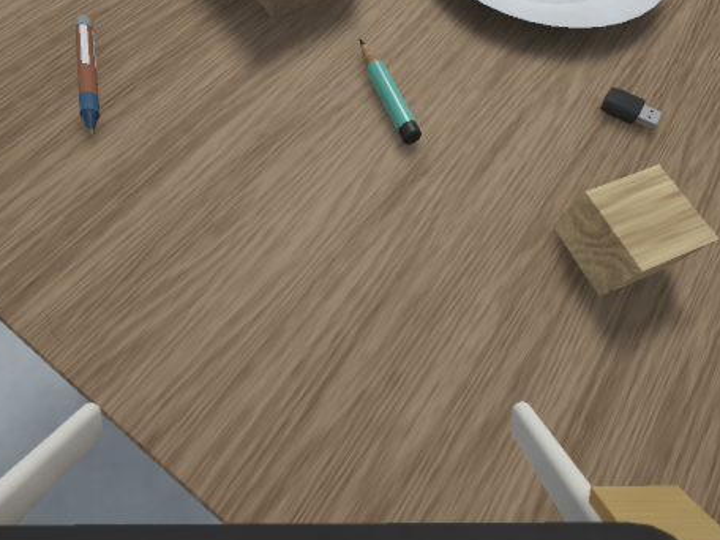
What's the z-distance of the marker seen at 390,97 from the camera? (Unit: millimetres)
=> The camera is separated from the marker seen at 390,97 by 256 mm.
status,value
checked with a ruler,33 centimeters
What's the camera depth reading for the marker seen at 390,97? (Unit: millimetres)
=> The z-distance from the camera to the marker seen at 390,97 is 330 mm.
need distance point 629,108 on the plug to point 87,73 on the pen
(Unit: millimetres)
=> Measured point to point, point 629,108 on the plug and point 87,73 on the pen are 423 mm apart.
